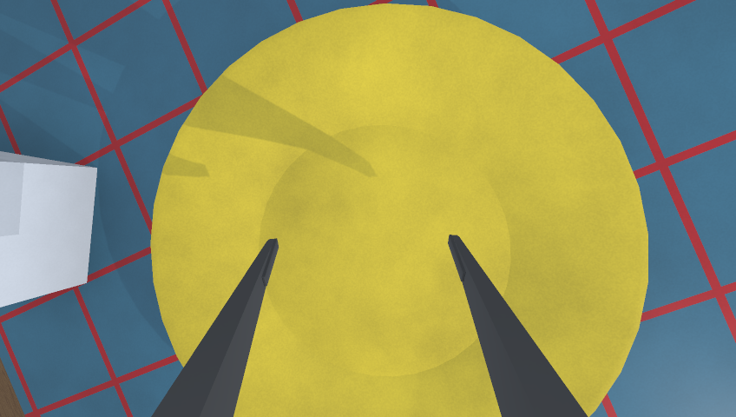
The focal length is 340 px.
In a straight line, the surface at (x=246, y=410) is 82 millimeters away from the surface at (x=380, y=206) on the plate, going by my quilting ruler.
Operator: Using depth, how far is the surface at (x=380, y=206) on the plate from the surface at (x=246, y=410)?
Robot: 82 millimeters
